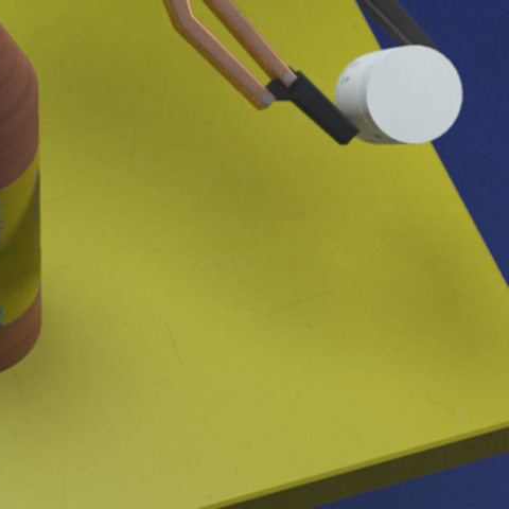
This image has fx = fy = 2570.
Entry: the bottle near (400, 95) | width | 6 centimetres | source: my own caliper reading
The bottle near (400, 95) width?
6 centimetres
